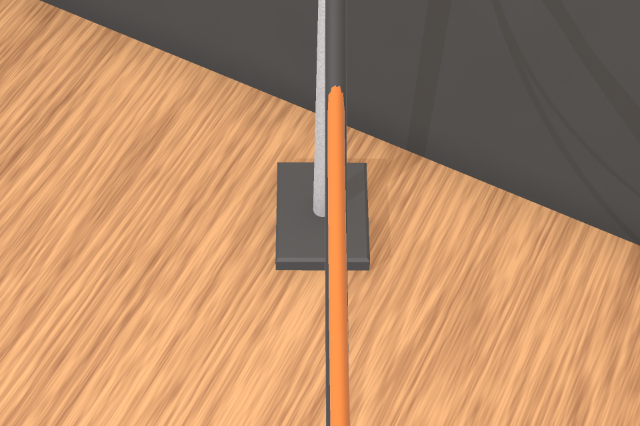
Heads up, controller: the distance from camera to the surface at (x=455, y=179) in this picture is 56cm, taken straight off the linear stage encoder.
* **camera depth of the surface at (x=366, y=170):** 54.9cm
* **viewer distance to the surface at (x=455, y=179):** 56cm
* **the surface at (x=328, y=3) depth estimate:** 34.4cm
